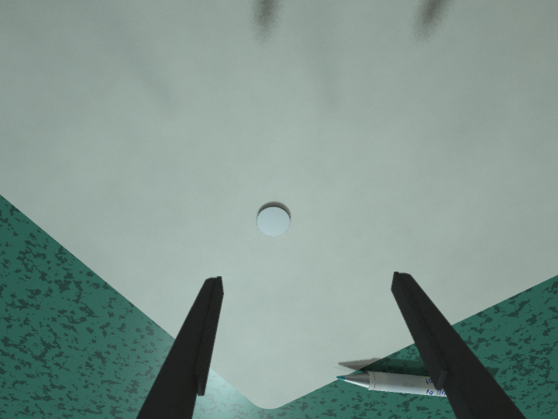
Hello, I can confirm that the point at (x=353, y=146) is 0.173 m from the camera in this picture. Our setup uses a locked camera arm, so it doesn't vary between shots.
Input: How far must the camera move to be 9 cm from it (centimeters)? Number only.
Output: 8.3
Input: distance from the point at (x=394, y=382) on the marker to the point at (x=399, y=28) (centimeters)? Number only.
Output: 22.4
